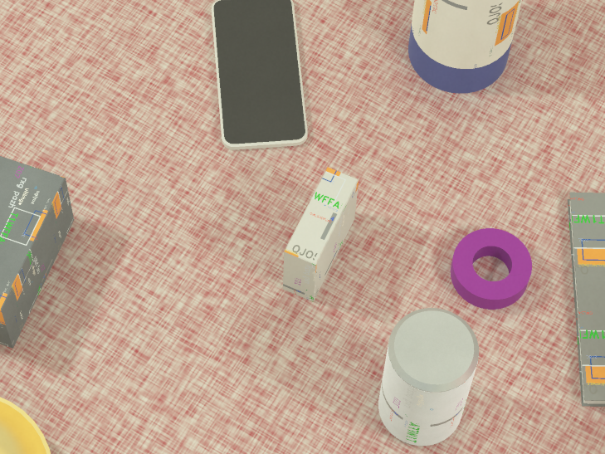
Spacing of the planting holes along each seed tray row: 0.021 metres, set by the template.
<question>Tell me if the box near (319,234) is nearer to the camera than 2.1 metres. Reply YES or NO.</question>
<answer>YES</answer>
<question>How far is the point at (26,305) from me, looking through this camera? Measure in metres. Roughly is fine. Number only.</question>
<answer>1.4</answer>
